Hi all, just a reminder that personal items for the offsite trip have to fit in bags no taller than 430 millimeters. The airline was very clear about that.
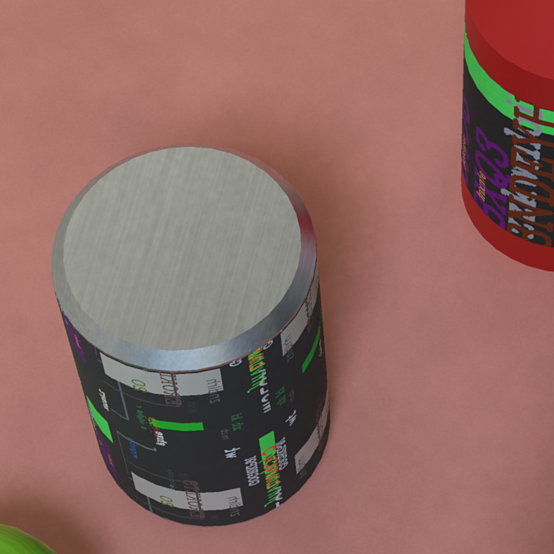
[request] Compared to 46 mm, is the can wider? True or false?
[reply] true
